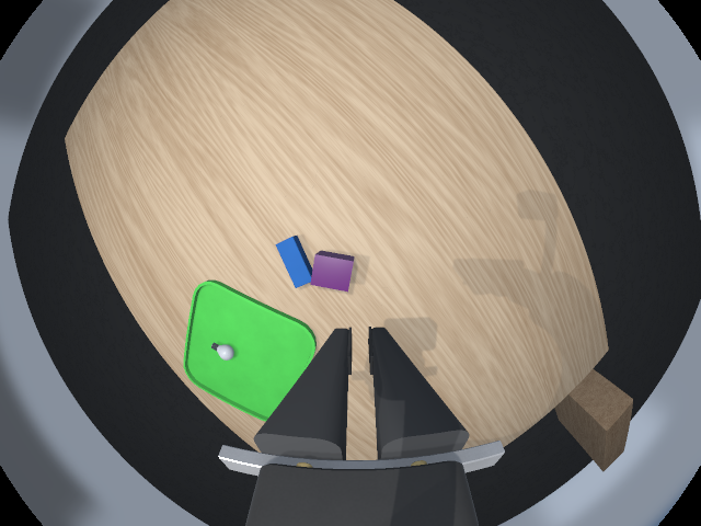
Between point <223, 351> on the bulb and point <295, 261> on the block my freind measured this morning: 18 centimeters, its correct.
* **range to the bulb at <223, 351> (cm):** 32.3
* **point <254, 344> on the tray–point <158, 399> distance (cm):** 153.7
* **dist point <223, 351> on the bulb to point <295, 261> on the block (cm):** 18
